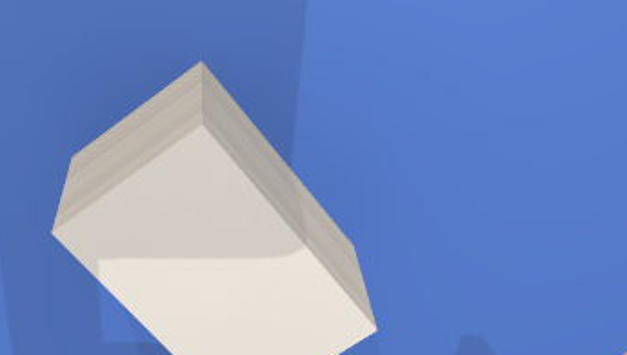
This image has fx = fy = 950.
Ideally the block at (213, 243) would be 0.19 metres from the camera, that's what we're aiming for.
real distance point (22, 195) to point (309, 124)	0.05 metres
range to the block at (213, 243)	0.14 metres
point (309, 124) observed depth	0.16 metres
